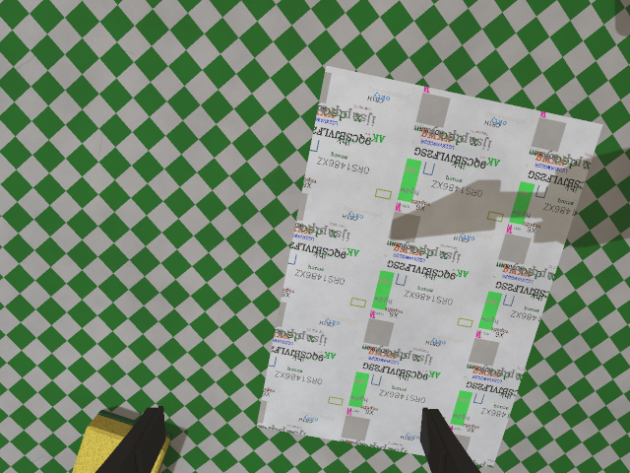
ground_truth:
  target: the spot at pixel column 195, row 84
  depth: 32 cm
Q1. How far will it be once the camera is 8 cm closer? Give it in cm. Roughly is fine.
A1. Going by the figure you gave, it's 24 cm.

